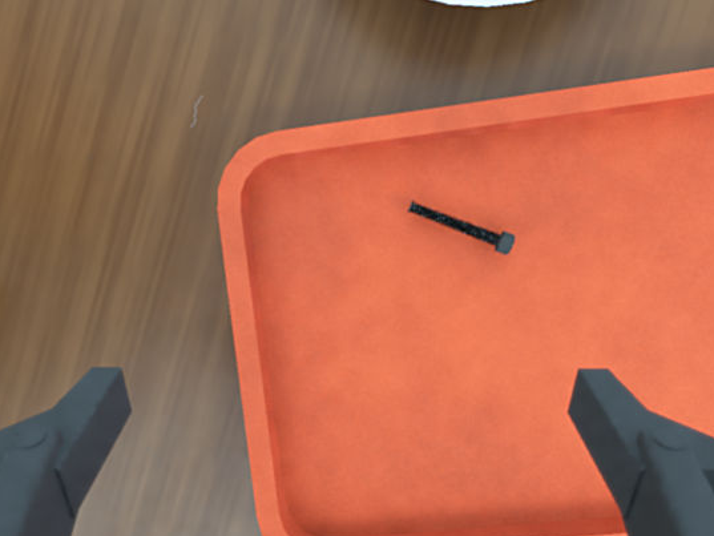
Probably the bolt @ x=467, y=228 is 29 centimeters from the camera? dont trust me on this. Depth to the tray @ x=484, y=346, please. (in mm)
159 mm
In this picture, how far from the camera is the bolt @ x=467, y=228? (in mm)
155 mm
